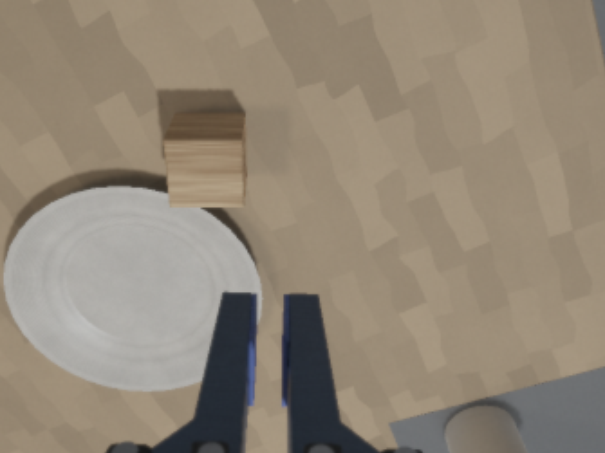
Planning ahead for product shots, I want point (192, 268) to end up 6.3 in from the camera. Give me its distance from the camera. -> 18.1 in
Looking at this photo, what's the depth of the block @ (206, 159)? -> 14.2 in
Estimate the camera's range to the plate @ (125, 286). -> 18.3 in
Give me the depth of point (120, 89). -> 15.1 in
